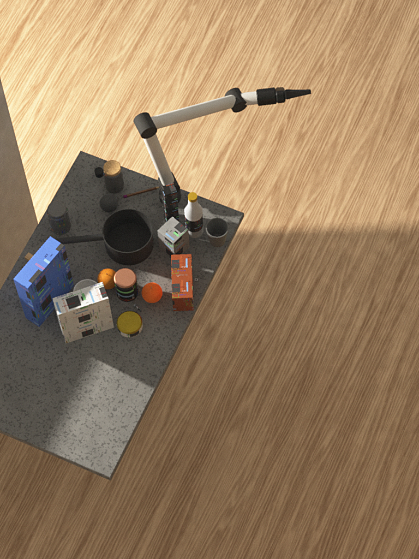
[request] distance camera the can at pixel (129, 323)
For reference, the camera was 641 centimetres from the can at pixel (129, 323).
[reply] Along the camera's viewing axis, the can at pixel (129, 323) is 641 centimetres out.
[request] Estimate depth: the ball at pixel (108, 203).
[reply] The distance from the camera to the ball at pixel (108, 203) is 666 centimetres.
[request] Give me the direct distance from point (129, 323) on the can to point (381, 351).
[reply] The 3D distance between point (129, 323) on the can and point (381, 351) comes to 184 centimetres.
